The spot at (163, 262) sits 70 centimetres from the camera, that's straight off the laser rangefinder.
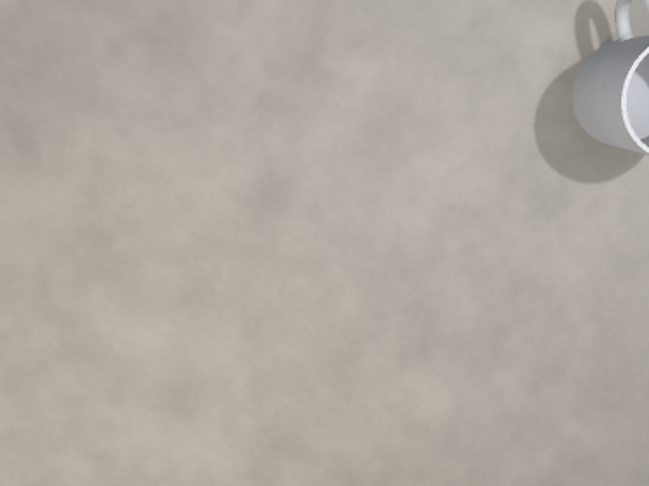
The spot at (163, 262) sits 70 centimetres from the camera.
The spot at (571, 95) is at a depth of 63 centimetres.
